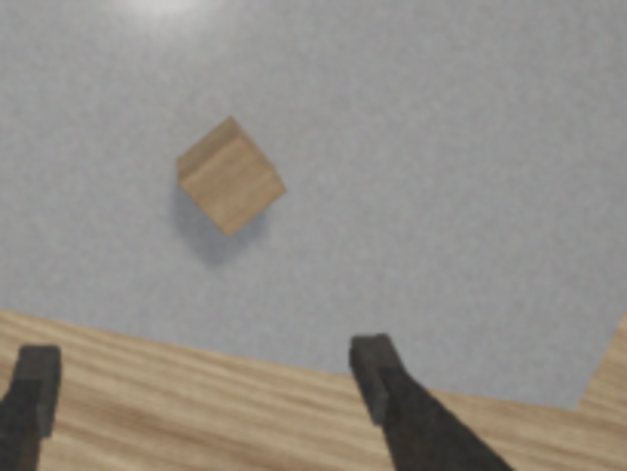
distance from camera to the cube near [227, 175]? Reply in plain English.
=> Its depth is about 26.4 cm.
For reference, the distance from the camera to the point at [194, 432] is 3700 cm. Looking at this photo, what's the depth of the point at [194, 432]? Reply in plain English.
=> Roughly 33.9 cm. The 3700 cm figure must have the wrong number or unit.
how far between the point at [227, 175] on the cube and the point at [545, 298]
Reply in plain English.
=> 16.6 cm
